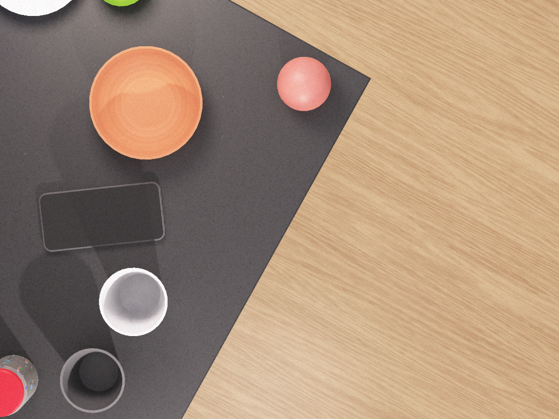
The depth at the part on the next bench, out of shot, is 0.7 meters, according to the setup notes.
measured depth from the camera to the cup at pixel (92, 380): 1.9 meters
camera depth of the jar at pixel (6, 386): 1.8 meters
